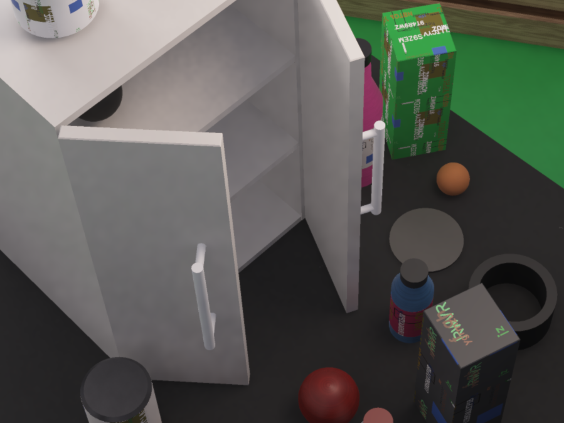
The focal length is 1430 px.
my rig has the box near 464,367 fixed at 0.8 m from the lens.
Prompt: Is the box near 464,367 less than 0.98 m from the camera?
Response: Yes

